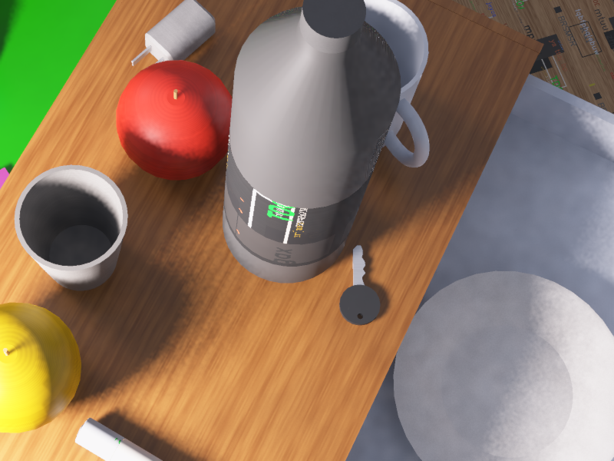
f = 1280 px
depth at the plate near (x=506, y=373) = 0.95 m
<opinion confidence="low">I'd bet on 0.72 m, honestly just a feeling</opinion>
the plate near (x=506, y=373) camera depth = 0.95 m
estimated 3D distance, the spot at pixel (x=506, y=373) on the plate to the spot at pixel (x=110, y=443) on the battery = 0.31 m
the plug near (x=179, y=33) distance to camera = 0.91 m
